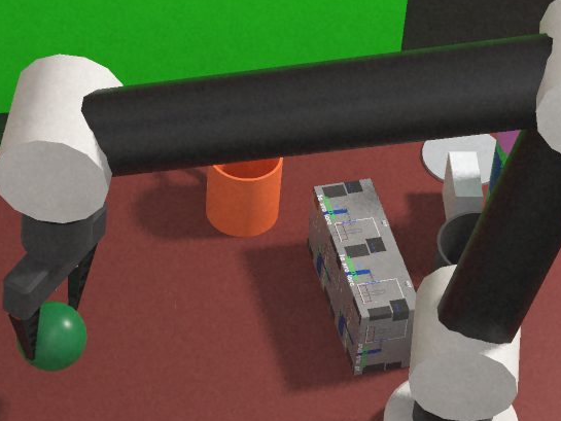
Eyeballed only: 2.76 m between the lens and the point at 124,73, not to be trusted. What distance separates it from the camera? The range from the camera to the point at 124,73 is 3.77 m.
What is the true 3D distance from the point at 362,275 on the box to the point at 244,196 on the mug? Measured point to point, the point at 362,275 on the box and the point at 244,196 on the mug are 0.17 m apart.
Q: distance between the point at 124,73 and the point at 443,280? Measured point to point, the point at 124,73 and the point at 443,280 are 1.69 m apart.
